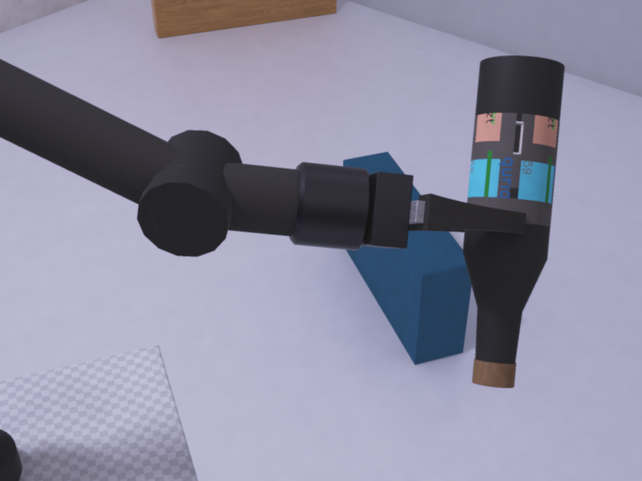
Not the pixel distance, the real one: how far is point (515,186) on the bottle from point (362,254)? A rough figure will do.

roughly 1.58 m

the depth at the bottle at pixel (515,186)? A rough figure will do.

roughly 0.62 m

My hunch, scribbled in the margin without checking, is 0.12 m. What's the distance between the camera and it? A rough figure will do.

roughly 0.62 m

